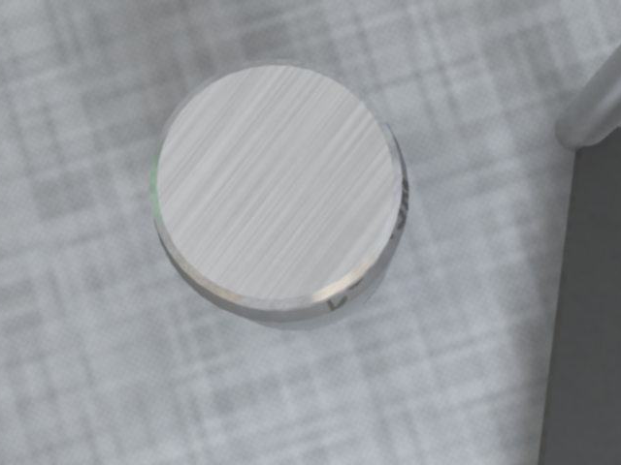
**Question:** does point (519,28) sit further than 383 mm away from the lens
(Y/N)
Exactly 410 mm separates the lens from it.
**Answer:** Y

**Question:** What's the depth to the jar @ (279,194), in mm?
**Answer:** 286 mm

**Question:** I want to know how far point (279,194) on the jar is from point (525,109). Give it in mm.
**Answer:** 149 mm

